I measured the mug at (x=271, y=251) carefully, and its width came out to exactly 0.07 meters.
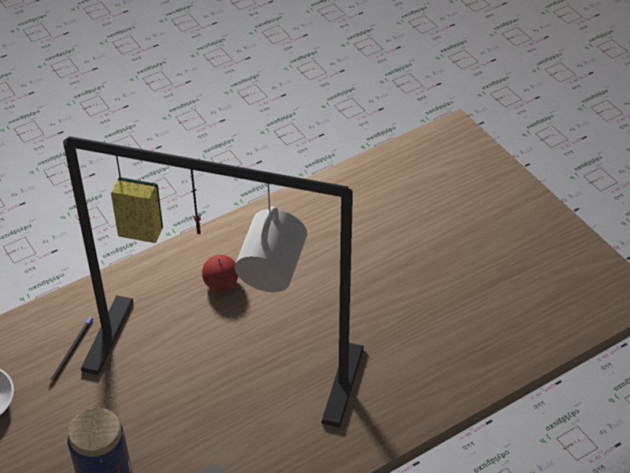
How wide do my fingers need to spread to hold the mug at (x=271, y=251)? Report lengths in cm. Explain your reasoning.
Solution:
True span ~ 7.0 cm (your figure)
So the width is 7.0 cm.
